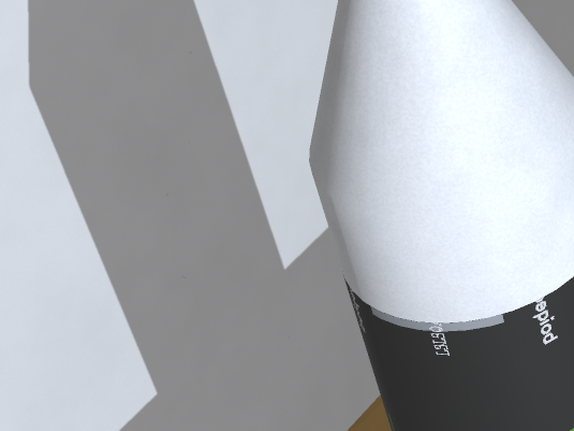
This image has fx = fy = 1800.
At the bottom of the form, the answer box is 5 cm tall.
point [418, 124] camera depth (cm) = 45
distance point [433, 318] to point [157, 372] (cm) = 36
